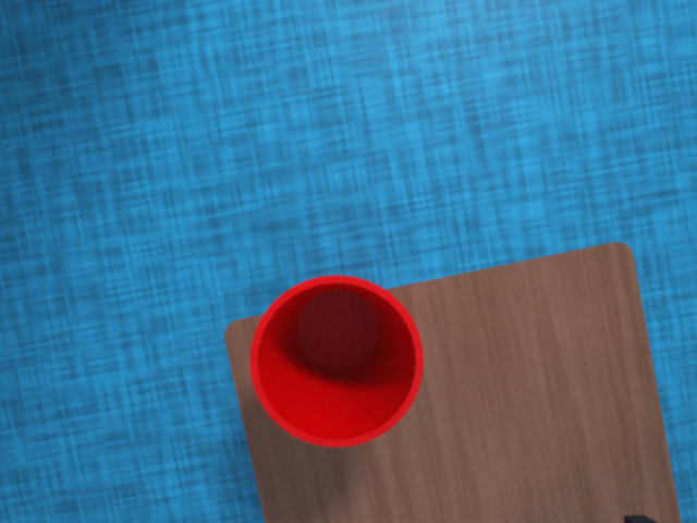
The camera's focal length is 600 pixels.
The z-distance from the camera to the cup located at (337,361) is 305 millimeters.
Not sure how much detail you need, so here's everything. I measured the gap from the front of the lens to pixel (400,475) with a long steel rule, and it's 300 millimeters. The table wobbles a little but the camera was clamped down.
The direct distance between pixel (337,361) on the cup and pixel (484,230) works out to 97 millimeters.
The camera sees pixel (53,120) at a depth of 289 millimeters.
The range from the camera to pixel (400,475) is 300 millimeters.
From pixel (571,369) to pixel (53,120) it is 282 millimeters.
